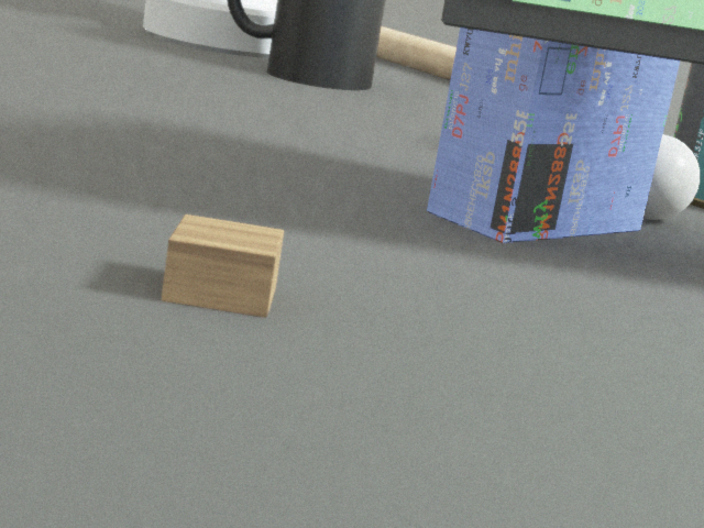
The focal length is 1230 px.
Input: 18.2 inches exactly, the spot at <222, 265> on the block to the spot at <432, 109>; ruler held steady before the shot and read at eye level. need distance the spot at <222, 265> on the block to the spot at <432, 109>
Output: 18.2 inches.
